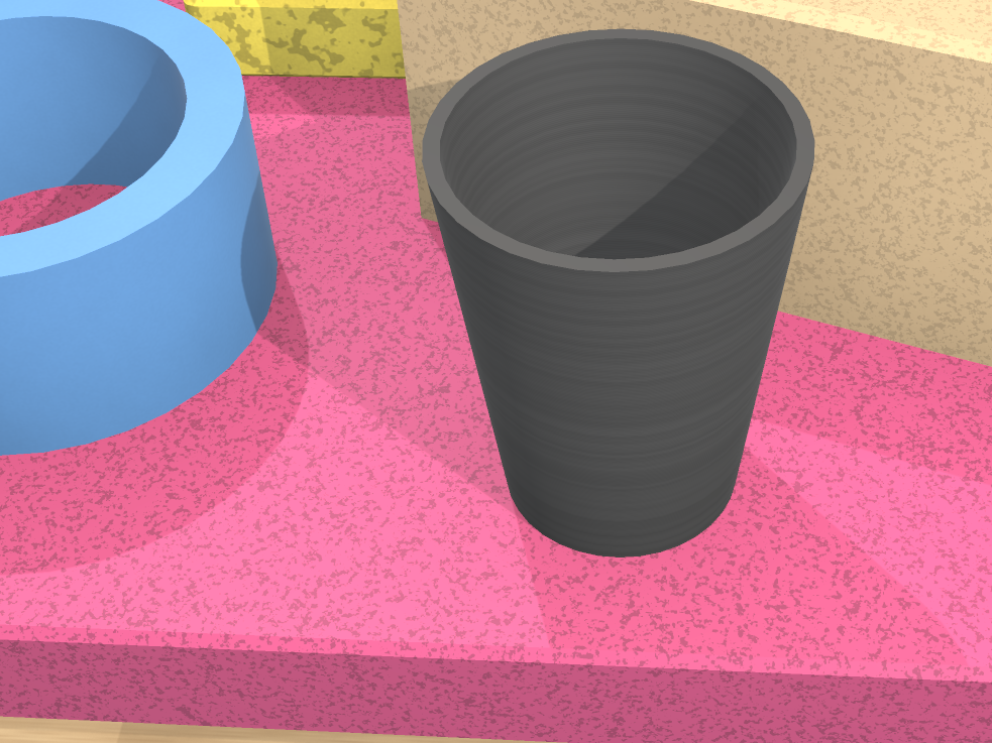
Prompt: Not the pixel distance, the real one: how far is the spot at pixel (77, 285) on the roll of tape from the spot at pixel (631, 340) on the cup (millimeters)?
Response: approximately 116 mm

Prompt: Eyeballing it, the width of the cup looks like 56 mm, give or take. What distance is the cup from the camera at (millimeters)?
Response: approximately 290 mm

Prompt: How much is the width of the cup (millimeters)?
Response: approximately 58 mm

